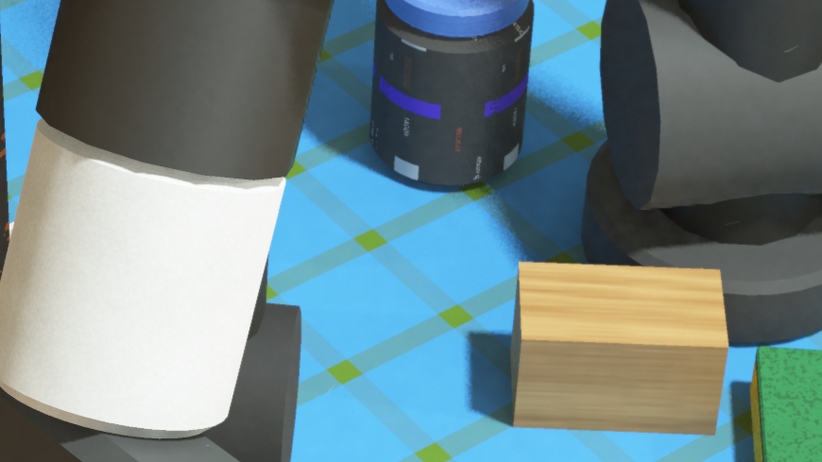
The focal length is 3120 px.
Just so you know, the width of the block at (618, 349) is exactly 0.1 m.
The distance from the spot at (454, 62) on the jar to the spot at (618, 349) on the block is 0.19 m.
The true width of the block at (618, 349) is 0.1 m.
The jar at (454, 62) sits 1.57 m from the camera.
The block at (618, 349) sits 1.46 m from the camera.
